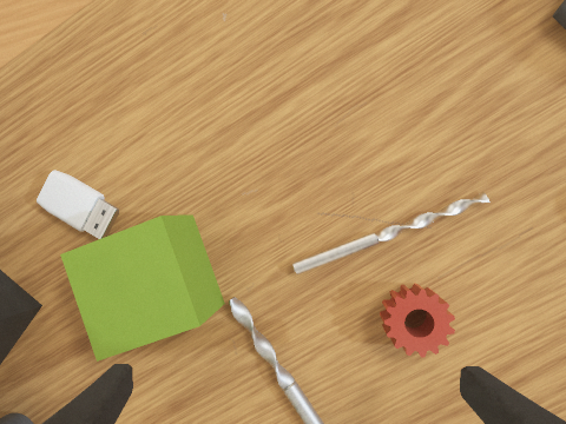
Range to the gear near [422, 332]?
around 172 mm
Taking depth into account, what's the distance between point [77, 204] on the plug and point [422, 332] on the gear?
around 139 mm
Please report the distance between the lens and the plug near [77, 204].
around 185 mm
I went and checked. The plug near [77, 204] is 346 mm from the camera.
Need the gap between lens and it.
346 mm
